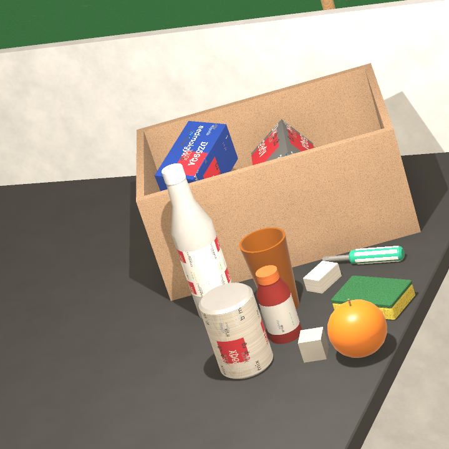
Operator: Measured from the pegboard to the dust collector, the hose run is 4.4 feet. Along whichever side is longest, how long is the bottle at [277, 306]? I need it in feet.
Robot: 0.4 feet
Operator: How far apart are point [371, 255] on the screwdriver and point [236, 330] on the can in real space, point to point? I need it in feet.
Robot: 1 foot
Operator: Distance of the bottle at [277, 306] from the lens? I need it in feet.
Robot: 7.3 feet
